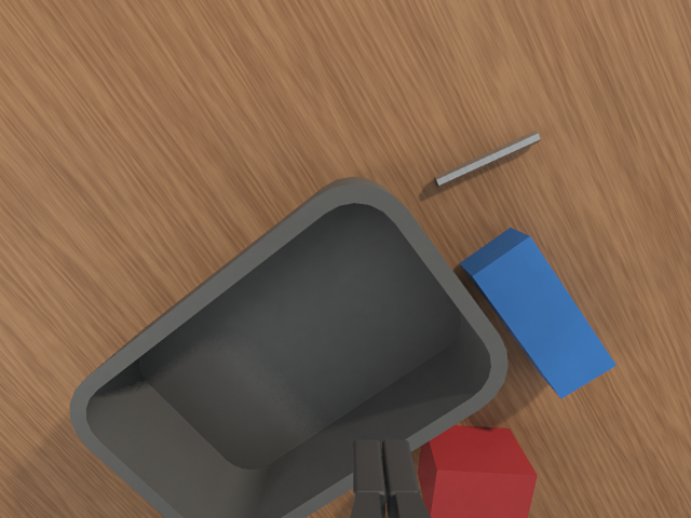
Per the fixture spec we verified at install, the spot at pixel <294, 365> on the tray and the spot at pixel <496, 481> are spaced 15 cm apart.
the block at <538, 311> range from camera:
24 cm.
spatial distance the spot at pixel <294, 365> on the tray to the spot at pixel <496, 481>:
15 cm.
